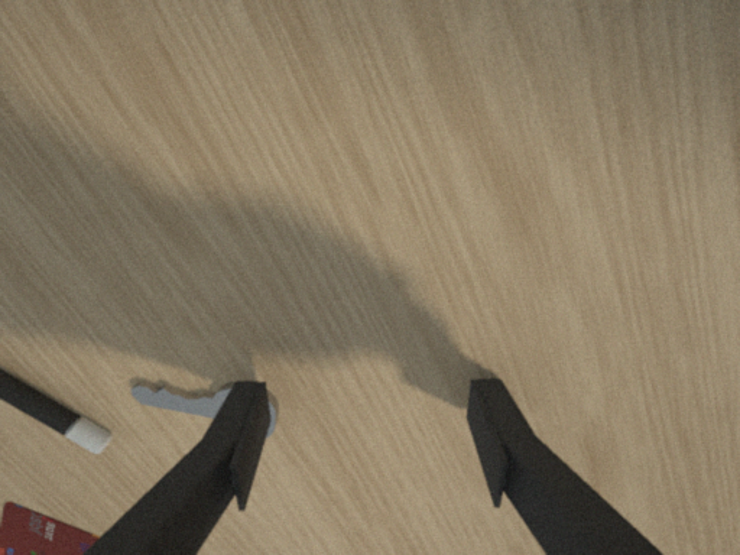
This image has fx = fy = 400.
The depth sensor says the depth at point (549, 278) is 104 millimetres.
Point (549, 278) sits 104 millimetres from the camera.
